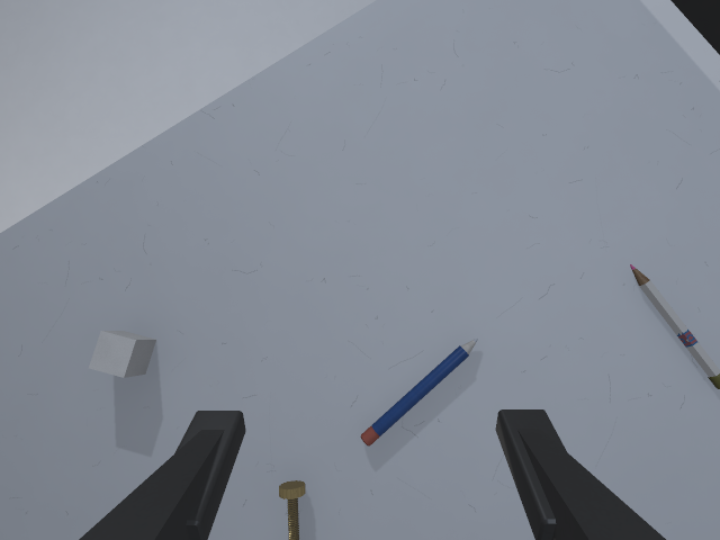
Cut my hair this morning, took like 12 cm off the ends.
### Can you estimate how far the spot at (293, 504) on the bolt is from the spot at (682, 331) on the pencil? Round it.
32 cm

